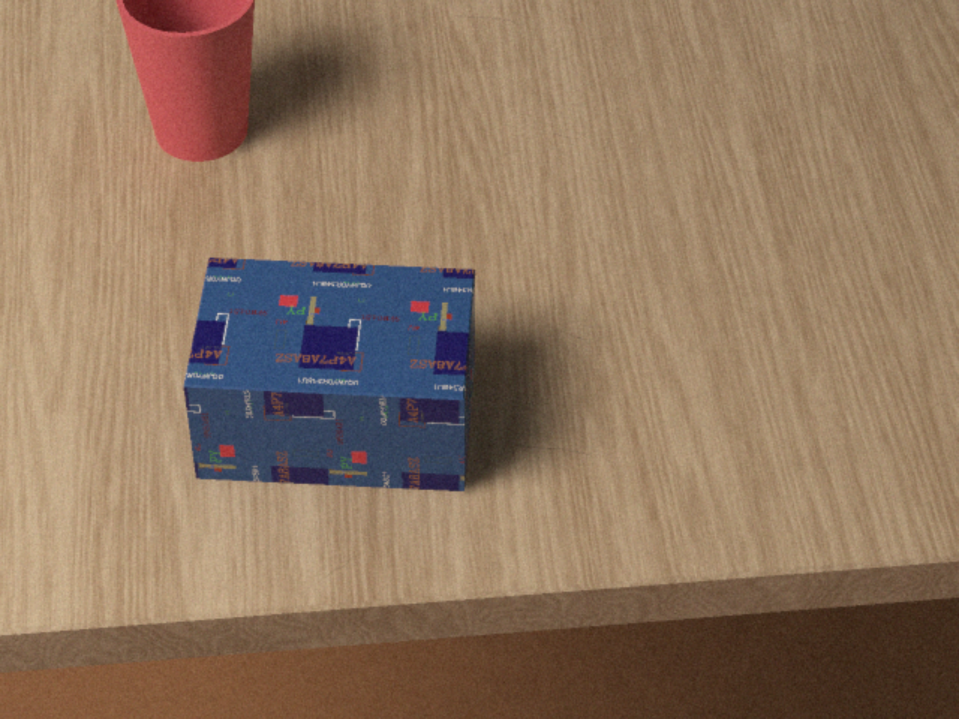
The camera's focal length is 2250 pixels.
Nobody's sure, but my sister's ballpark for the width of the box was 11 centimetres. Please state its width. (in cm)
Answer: about 11.9 centimetres
